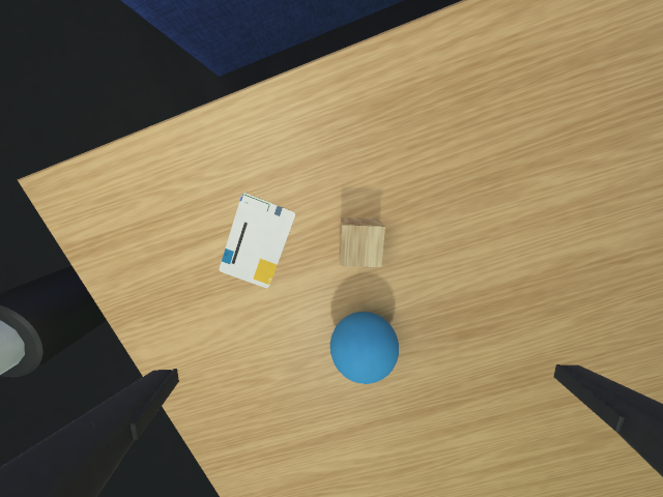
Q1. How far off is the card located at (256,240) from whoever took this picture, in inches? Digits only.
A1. 11.2

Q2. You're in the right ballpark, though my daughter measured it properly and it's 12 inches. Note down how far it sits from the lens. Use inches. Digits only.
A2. 12

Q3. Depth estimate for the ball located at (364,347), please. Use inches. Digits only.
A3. 10.5

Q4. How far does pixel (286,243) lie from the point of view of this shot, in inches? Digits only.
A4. 12.1

